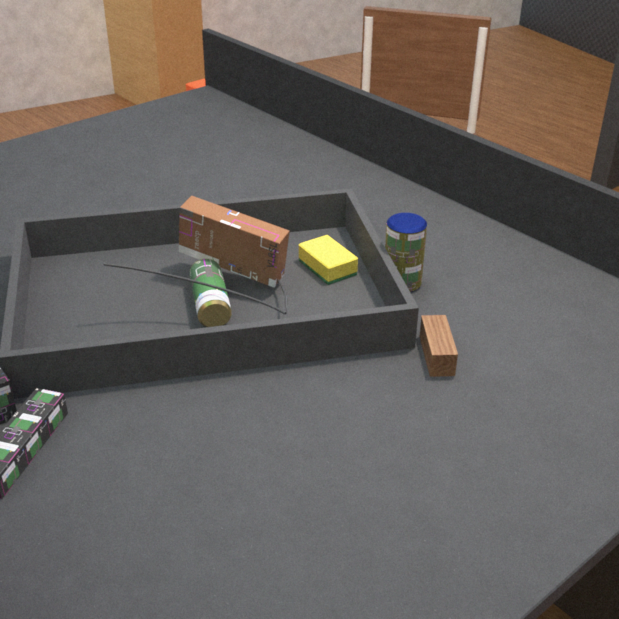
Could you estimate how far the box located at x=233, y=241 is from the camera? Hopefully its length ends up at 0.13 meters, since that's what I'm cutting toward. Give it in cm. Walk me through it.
True span ~ 18.7 cm
Endpoints: (179, 222), (285, 260)
Span in the image = sqrt((285 - 179)**2 + (260 - 222)**2) = 113 px
Focal length ~ 870 px
Depth = focal length * true span / span in the image = 870 * 18.7 / 113 = 144.0 cm
